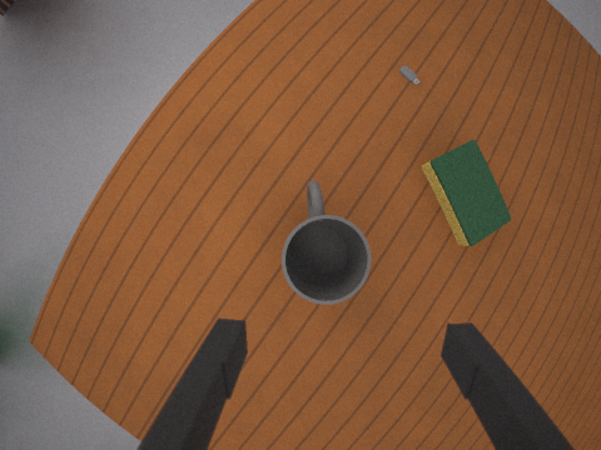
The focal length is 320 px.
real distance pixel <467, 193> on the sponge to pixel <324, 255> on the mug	0.179 meters
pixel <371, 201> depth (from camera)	0.361 meters
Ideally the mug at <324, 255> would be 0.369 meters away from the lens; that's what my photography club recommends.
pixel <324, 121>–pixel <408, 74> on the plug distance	0.13 meters
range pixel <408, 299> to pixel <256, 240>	0.189 meters
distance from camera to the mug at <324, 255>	0.352 meters
